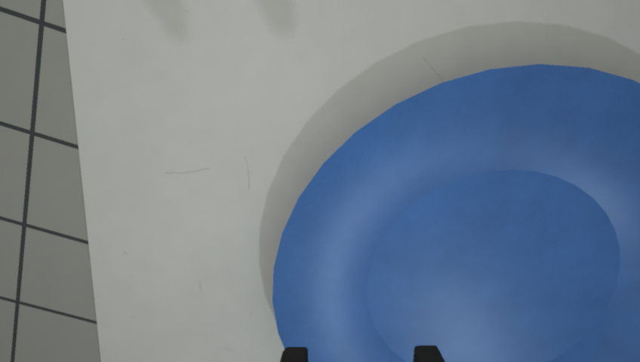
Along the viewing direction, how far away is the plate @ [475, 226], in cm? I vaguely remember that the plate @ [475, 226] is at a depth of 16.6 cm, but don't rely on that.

20.5

